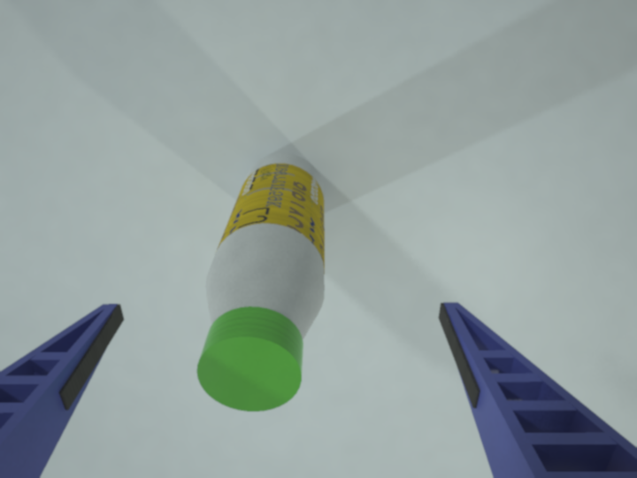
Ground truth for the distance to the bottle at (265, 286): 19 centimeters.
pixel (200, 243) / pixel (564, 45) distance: 28 centimeters
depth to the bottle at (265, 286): 19 centimeters
